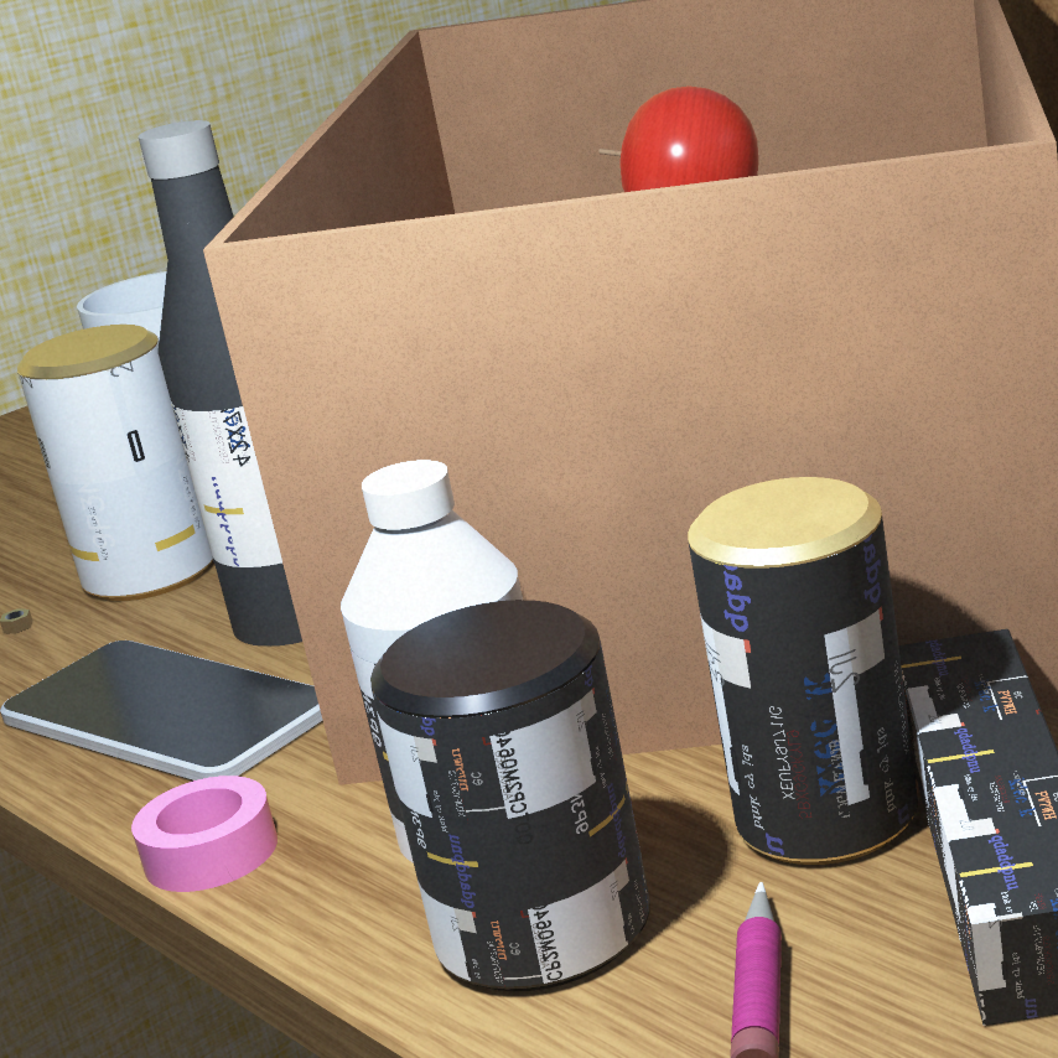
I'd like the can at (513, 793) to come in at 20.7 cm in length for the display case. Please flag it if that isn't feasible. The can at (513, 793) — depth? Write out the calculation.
Physical span ≈ 12.6 cm
Endpoints: (474, 606), (550, 986)
Span in pixels = √((550 − 474)² + (986 − 606)²) = 388 px
Focal length ≈ 2100 px
Distance from the camera = focal length × physical span ÷ span in pixels = 2100 × 12.6 ÷ 388 = 68.2 cm
